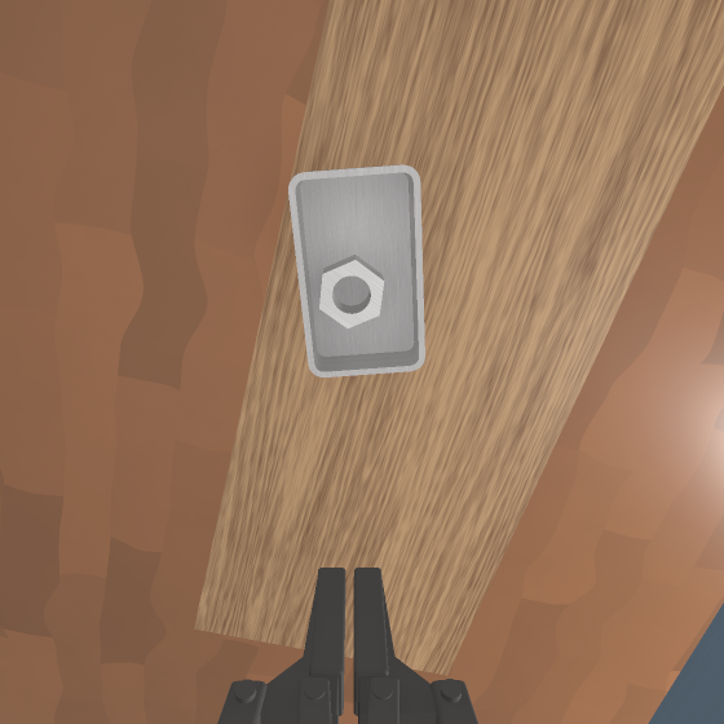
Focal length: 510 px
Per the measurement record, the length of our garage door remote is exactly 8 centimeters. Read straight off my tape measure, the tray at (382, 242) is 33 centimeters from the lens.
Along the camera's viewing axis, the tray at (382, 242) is 33 centimeters out.
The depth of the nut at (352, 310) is 33 centimeters.
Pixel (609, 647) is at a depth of 47 centimeters.
